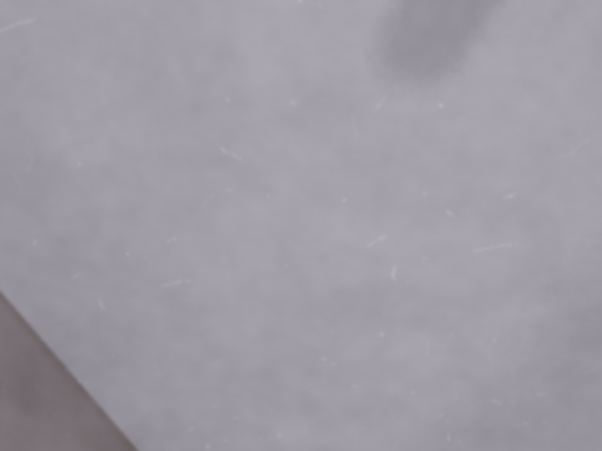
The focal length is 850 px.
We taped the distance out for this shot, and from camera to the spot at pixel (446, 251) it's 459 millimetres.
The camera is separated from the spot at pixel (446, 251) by 459 millimetres.
